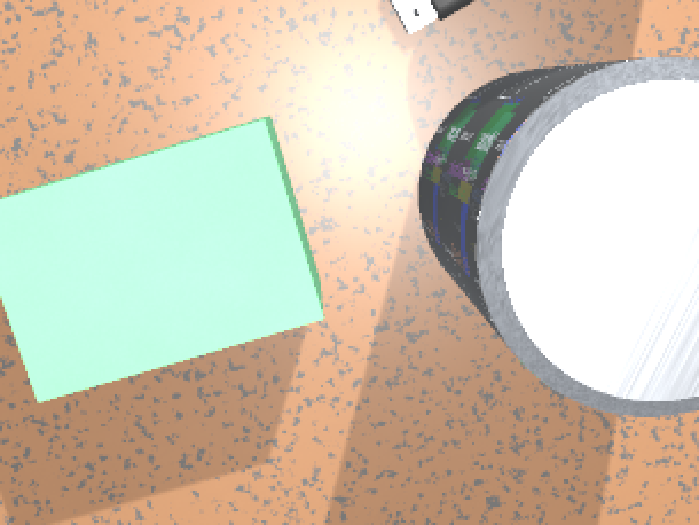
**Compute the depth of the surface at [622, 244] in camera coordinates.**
roughly 0.221 meters

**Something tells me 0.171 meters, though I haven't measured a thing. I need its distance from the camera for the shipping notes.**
roughly 0.221 meters

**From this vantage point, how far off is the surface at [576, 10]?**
roughly 0.336 meters

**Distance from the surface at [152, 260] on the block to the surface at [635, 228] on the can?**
roughly 0.114 meters

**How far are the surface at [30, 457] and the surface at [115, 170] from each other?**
roughly 0.111 meters

